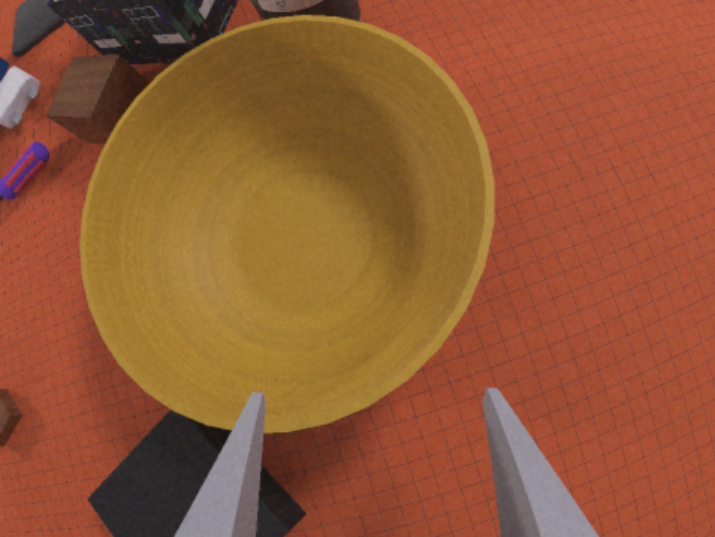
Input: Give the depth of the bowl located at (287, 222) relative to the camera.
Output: 22 cm
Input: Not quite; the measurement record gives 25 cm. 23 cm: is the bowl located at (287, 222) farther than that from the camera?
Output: yes
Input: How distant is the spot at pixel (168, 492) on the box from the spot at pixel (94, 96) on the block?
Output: 23 cm
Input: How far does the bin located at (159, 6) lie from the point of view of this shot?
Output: 23 cm
